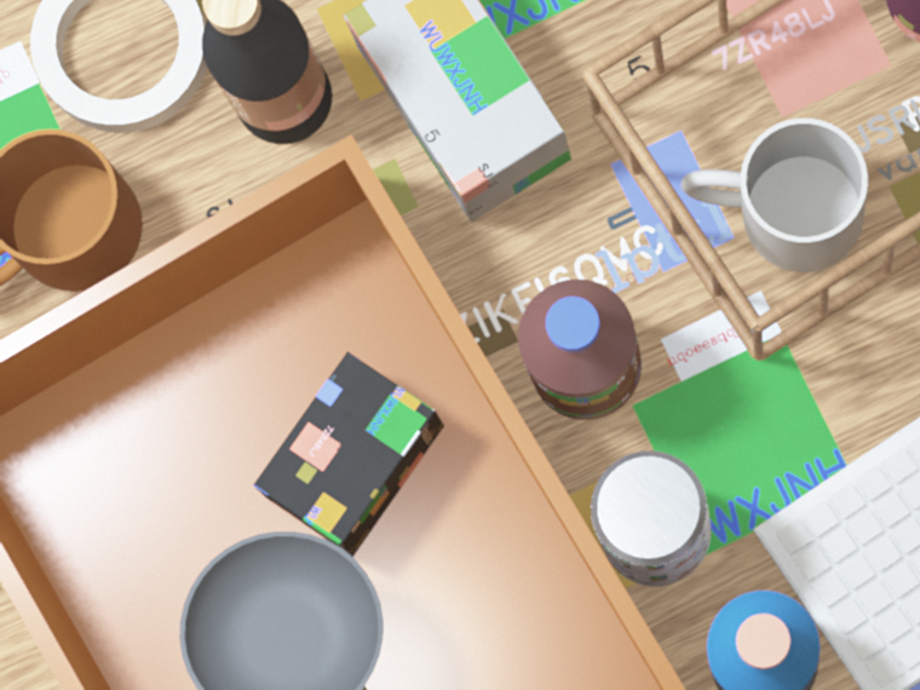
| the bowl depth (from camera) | 2.18 m |
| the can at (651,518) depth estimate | 2.15 m |
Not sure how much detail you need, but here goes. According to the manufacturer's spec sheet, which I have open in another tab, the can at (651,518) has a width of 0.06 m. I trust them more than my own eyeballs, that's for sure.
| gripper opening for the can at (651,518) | 0.06 m |
